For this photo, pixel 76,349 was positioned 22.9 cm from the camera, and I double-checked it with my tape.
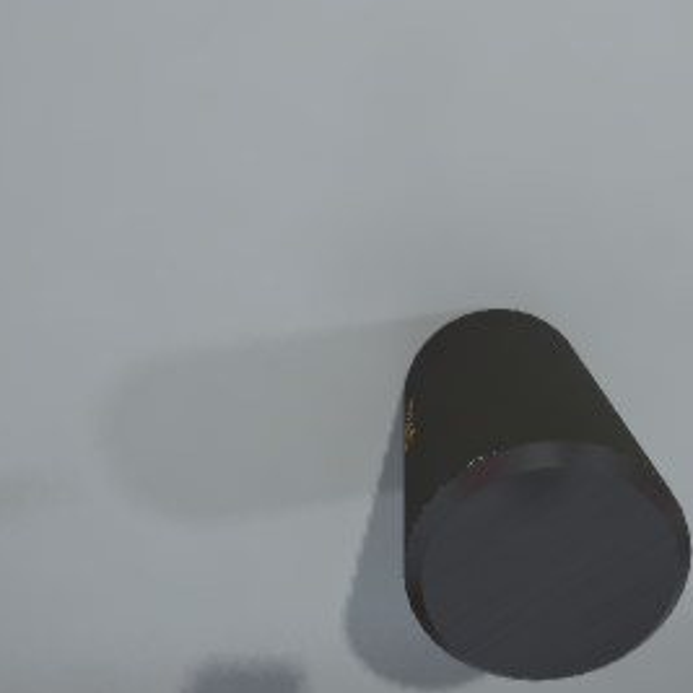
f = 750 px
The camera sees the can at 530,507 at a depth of 12.5 cm.
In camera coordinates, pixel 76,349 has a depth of 22.9 cm.
